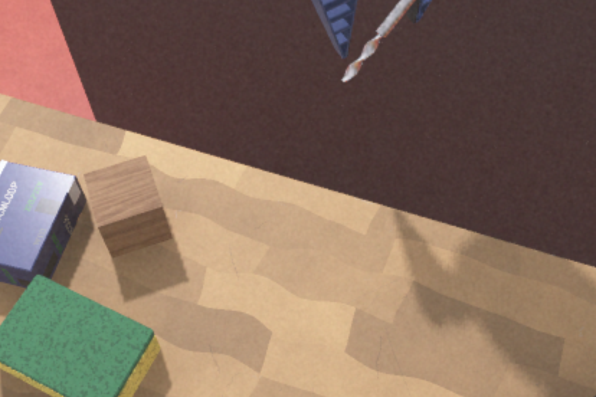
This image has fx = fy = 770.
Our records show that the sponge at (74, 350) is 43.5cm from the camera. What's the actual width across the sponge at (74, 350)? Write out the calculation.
Depth = 43.5 cm (as stated)
Edge pixels: (47, 393), (96, 302)
Size in pixels = √((96 − 47)² + (393 − 302)²) = 103 px
Real size = depth × size in pixels / focal length = 43.5 × 103 / 770 = 5.8 cm
